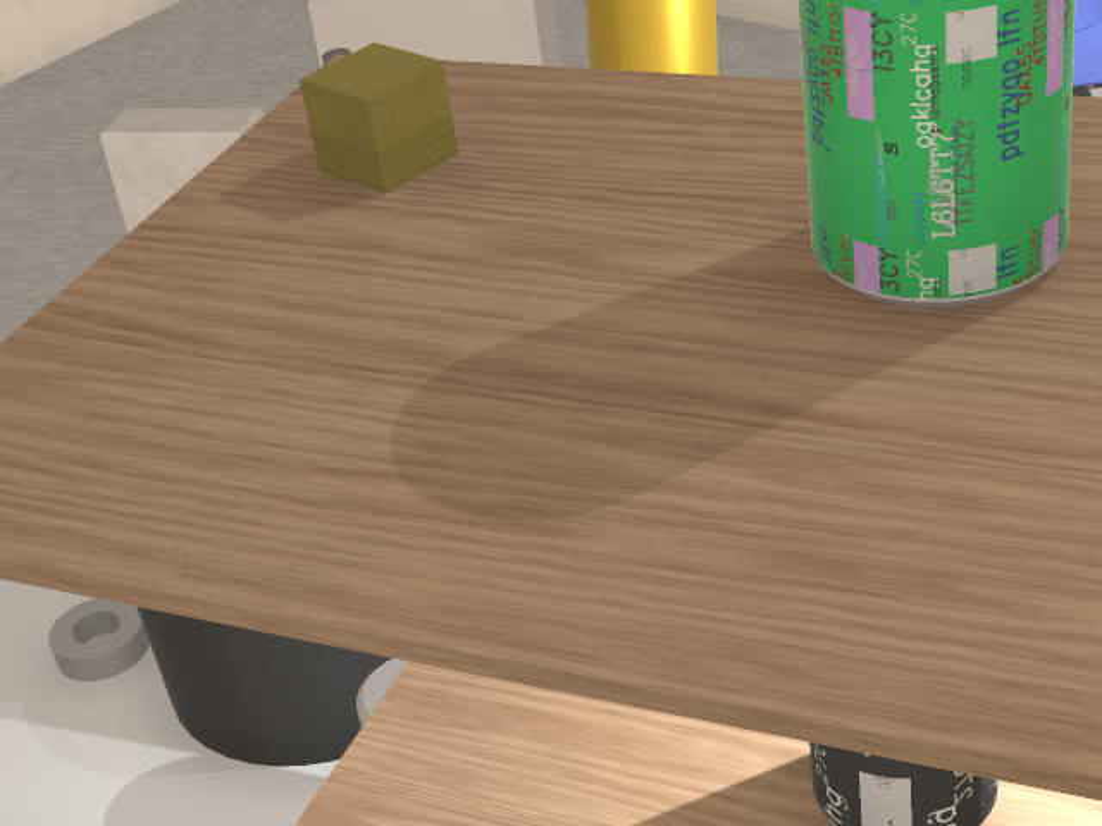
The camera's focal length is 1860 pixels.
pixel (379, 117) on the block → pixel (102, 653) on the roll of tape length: 71.5 centimetres
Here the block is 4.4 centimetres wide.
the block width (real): 4.4 centimetres
